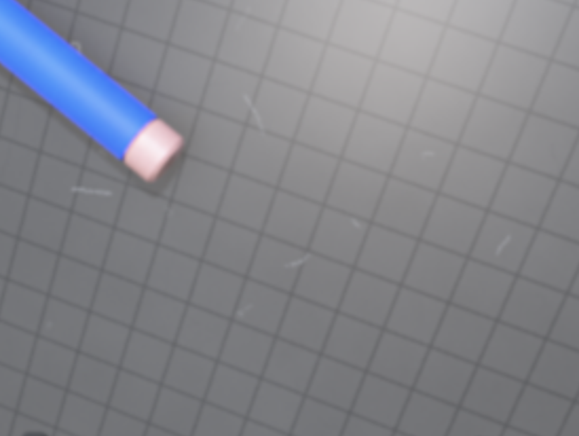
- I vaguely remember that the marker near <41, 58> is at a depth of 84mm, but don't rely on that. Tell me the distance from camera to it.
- The marker near <41, 58> is at a depth of 178mm.
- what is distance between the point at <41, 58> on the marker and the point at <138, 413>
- The Euclidean distance from the point at <41, 58> on the marker to the point at <138, 413> measures 98mm.
